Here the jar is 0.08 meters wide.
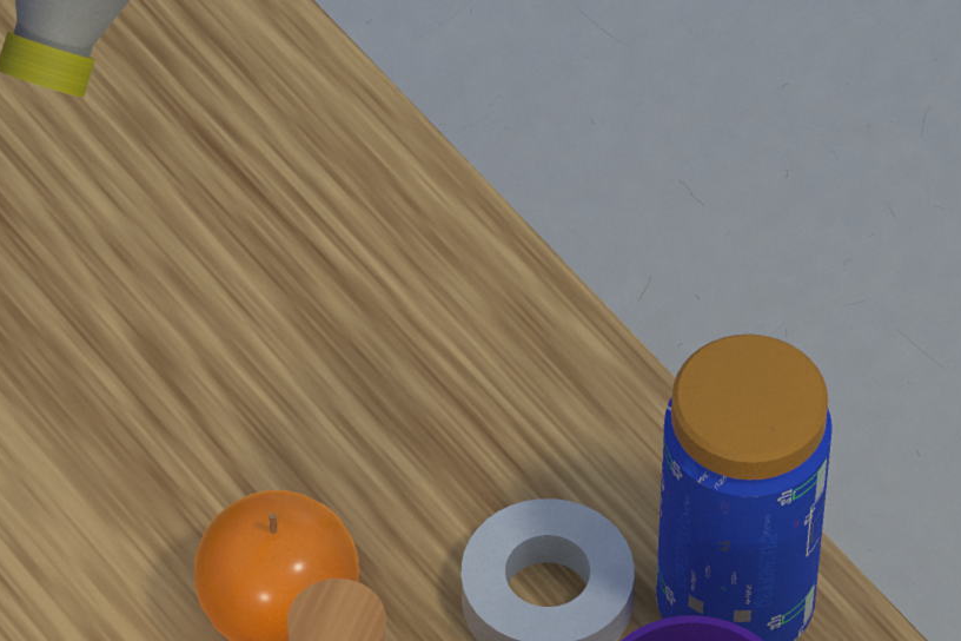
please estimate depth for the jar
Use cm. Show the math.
Real span ≈ 8.0 cm (as stated)
Edge pixels: (660, 483), (824, 499)
Span in pixels = sqrt((824 - 660)^2 + (499 - 483)^2) = 165 px
Focal length ≈ 4870 px
Distance = focal length * real span / span in pixels = 4870 * 8.0 / 165 = 236.1 cm
